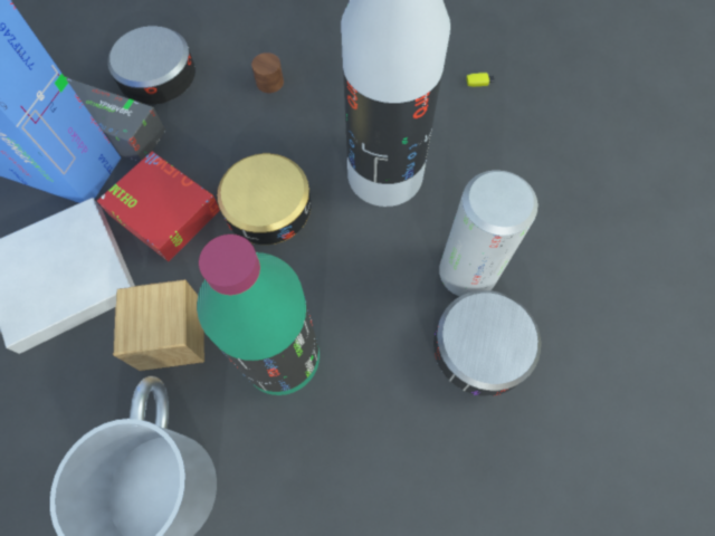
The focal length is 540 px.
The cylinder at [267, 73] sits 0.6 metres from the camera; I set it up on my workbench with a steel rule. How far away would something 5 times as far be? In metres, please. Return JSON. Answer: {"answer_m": 3}
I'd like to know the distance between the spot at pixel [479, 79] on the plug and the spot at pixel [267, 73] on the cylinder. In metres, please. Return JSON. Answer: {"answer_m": 0.242}
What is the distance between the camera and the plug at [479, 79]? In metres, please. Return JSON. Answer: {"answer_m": 0.621}
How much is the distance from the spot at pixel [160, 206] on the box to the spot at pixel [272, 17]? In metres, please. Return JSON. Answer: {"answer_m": 0.303}
